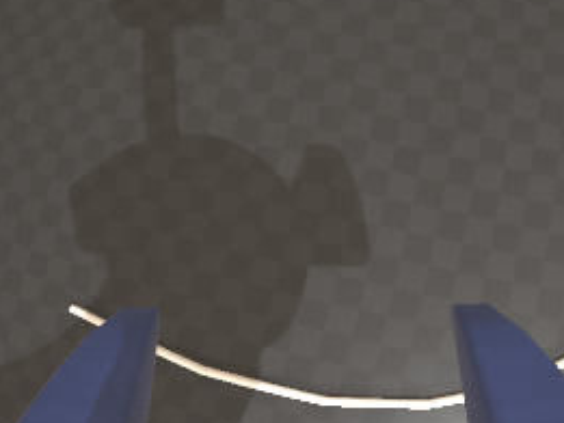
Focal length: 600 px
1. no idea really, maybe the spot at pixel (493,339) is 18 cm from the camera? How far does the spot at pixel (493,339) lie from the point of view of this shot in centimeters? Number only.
11.9
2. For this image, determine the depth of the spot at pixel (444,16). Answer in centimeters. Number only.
32.1
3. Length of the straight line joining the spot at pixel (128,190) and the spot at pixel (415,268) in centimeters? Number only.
16.4
